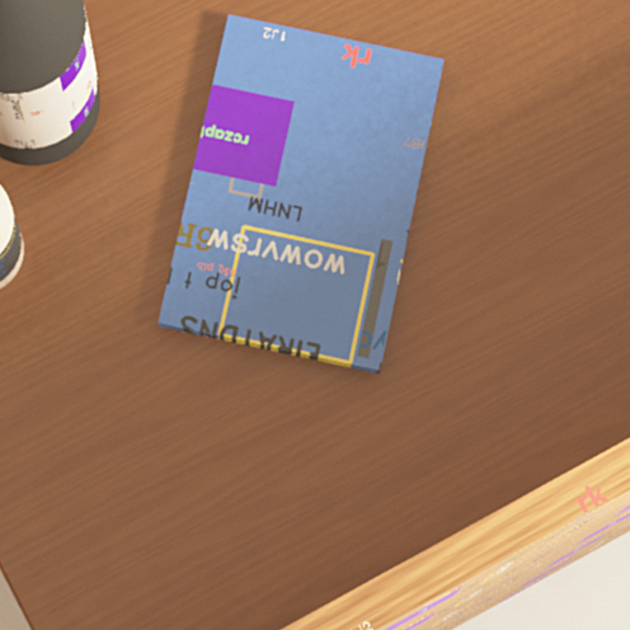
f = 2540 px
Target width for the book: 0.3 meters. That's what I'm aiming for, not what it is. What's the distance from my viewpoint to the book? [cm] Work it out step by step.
Real span ~ 12.5 cm
Endpoints: (193, 170), (410, 216)
Span in pixels = sqrt((410 - 193)**2 + (216 - 170)**2) = 222 px
Depth = focal length * real span / span in pixels = 2540 * 12.5 / 222 = 143.0 cm
